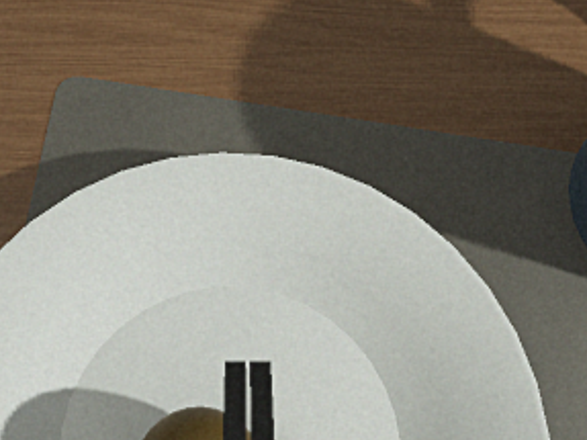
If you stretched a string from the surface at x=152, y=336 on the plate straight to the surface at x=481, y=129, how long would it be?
167 mm.
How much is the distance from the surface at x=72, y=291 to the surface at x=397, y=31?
184 mm.
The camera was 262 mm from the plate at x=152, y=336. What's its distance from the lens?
262 mm.
